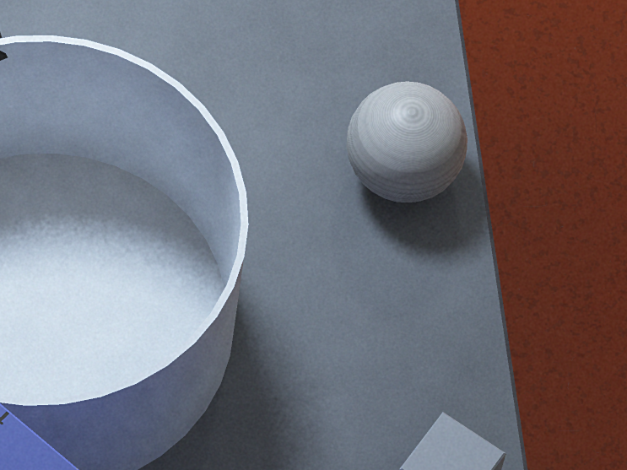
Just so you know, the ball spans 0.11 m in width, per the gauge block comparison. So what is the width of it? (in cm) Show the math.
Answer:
Real span ≈ 11.0 cm (from the question)
There's nothing to calculate: the width is 11.0 cm.
